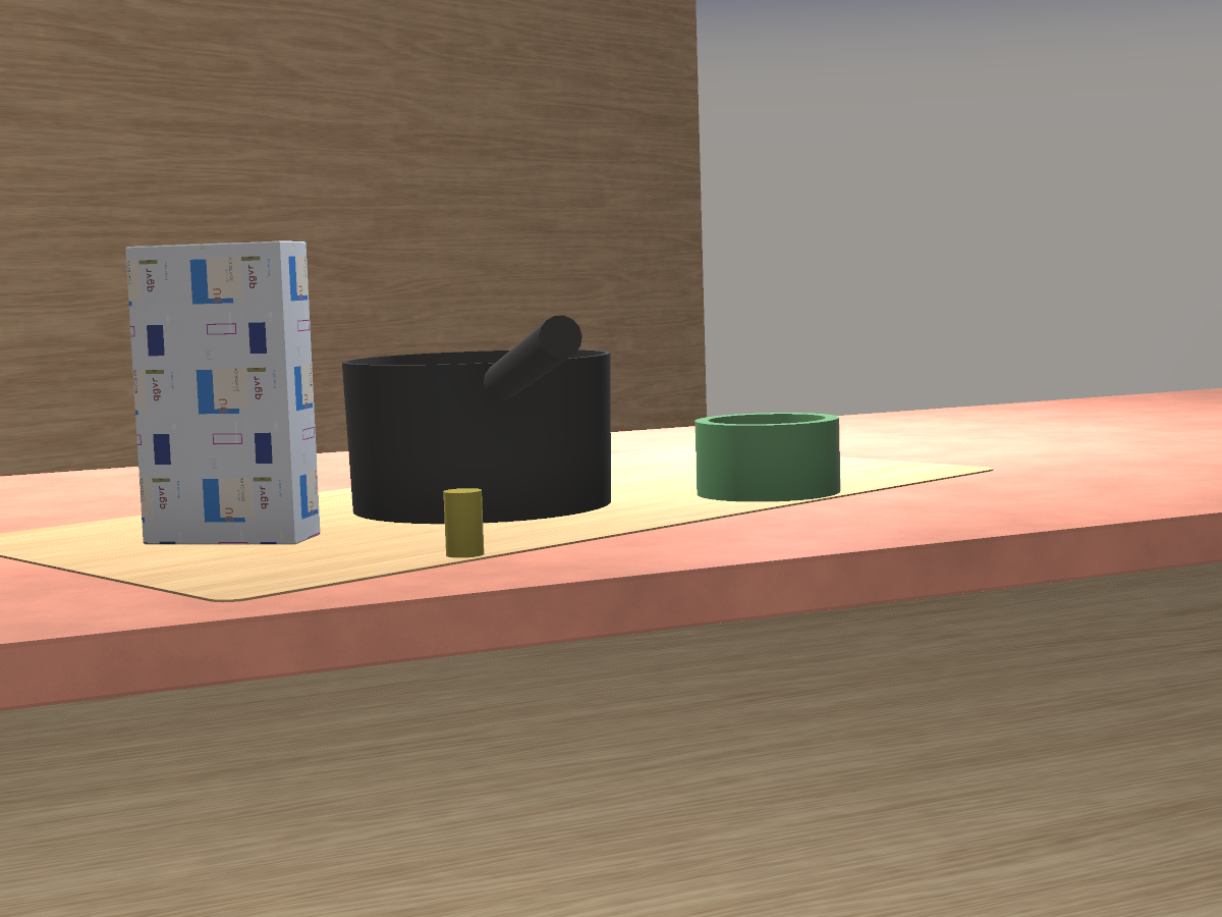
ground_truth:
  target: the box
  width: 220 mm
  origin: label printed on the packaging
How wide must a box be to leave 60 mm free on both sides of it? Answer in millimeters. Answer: 340 mm
